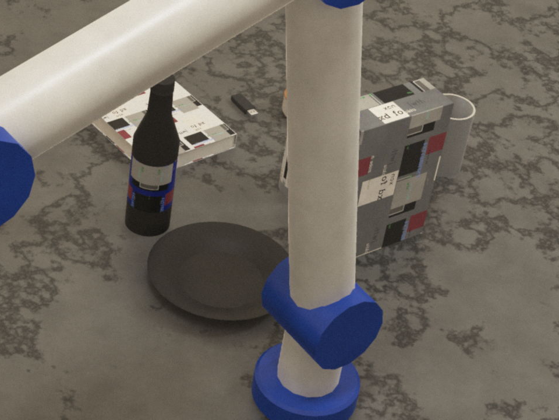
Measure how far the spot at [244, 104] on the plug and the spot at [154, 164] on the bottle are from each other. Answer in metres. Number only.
0.36
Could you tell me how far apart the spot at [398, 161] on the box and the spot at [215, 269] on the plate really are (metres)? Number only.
0.28
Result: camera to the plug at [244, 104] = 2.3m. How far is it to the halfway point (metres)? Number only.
1.15
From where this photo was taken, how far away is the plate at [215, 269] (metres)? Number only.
2.01
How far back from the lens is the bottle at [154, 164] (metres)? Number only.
1.98
